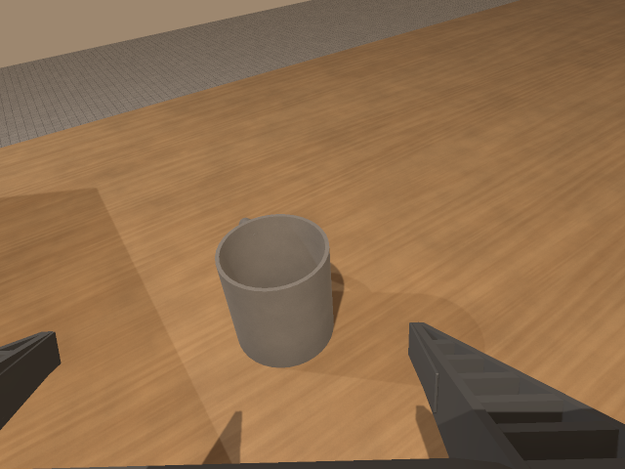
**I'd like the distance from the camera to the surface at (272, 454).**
28.3 centimetres

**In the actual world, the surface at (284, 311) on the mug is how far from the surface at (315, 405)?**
7.7 centimetres

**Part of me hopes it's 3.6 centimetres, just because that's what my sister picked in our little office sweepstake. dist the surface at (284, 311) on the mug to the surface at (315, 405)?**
7.7 centimetres

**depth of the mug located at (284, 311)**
29 centimetres

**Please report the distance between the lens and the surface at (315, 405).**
30.8 centimetres

